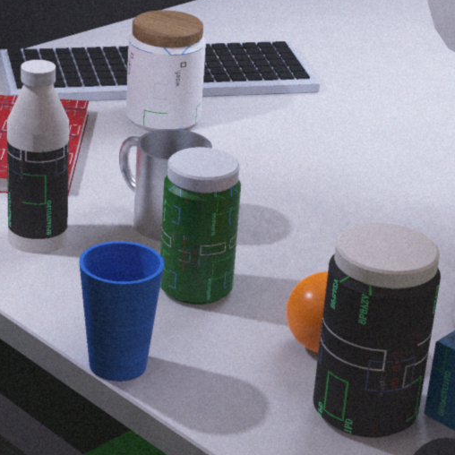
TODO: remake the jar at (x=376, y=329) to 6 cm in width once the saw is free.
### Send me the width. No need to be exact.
~8 cm

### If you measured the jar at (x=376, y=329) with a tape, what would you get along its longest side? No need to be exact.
~16 cm

